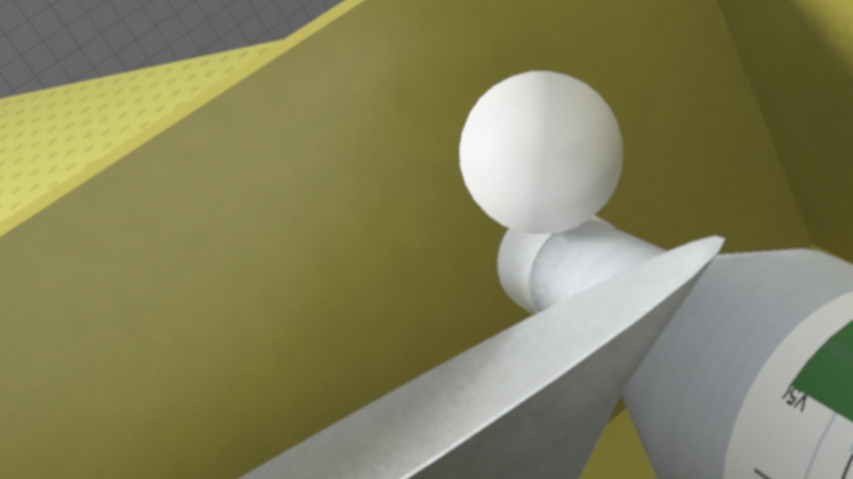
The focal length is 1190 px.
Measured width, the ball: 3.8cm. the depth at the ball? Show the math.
Real span = 3.8 cm (from the question)
Opposite edges: (460, 152), (622, 152)
Span in the image = 622 - 460 = 162 px
Distance = focal length * real span / span in the image = 1190 * 3.8 / 162 = 27.9 cm
